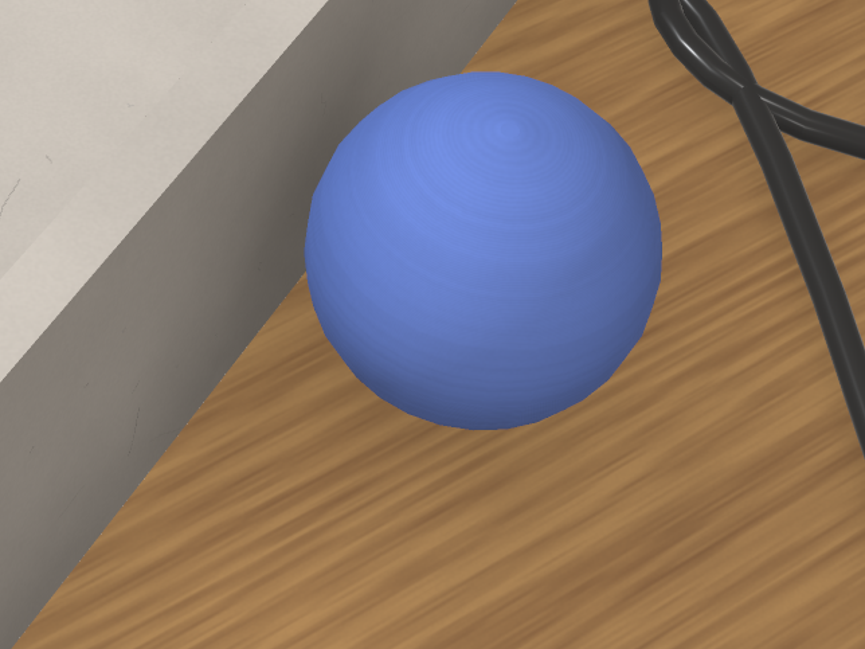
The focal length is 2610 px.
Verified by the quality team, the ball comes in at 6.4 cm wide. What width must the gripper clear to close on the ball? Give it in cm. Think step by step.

Actual span = 6.4 cm, as given
No estimate is needed, so the answer is 6.4 cm.
